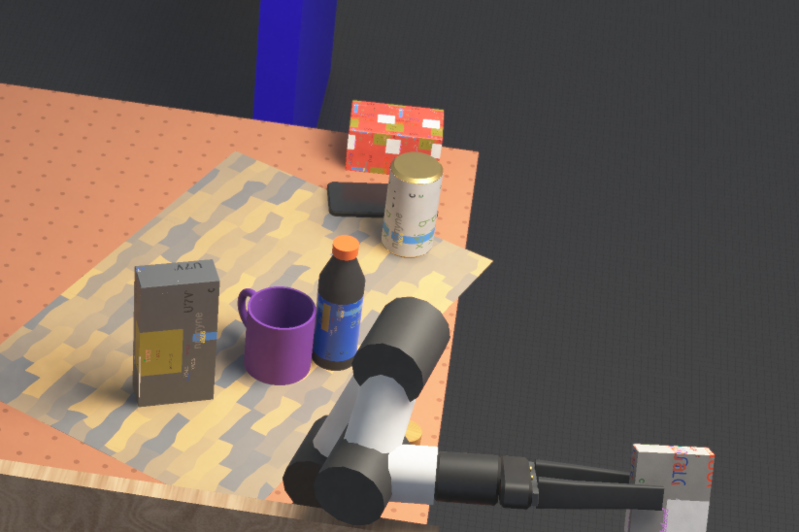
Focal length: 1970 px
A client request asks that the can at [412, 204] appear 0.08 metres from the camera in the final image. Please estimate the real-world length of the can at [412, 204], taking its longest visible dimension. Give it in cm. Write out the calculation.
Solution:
Distance ≈ 248.5 cm
Opposite edges: (404, 256), (419, 152)
Size in pixels = √((419 - 404)² + (256 - 152)²) = 105 px
Physical size = distance · size in pixels / focal length = 248.5 · 105 / 1970 = 13.2 cm
